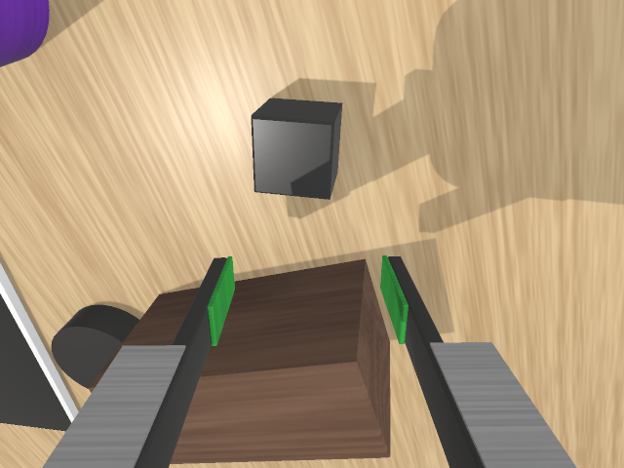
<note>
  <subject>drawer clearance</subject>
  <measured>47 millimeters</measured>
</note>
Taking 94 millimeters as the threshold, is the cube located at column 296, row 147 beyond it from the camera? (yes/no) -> Yes.
